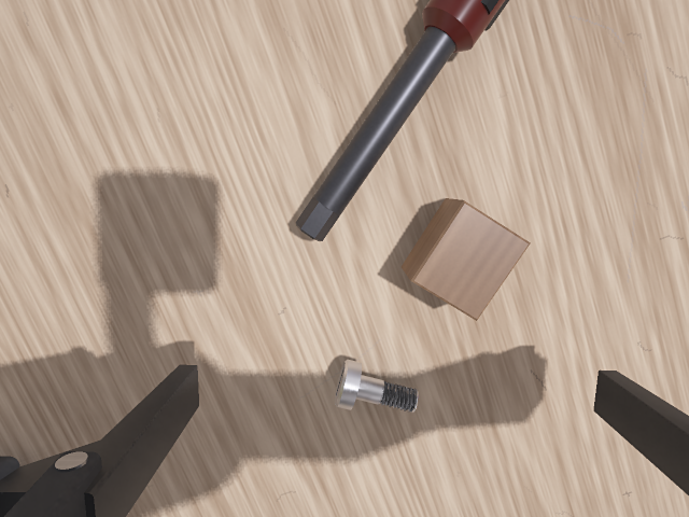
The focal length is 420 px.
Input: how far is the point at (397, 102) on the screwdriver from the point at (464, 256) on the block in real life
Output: 4.6 cm
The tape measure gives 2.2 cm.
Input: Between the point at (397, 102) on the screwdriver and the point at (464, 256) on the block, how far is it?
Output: 2.2 cm
